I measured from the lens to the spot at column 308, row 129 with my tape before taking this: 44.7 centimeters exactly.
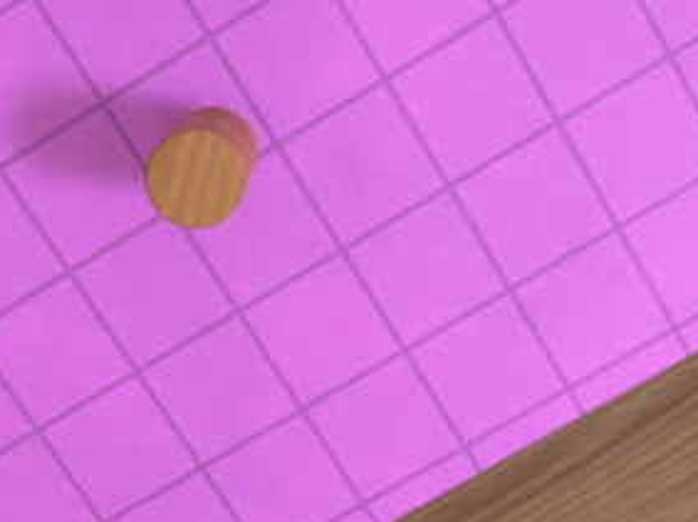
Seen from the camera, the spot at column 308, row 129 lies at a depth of 44.7 centimeters.
